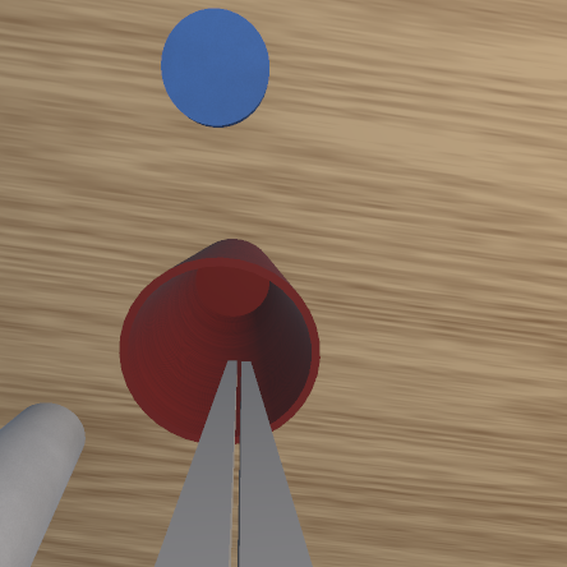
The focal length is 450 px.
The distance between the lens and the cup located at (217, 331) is 243 millimeters.
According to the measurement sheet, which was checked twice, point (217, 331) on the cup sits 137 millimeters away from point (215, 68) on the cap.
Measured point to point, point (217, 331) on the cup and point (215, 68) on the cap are 137 millimeters apart.
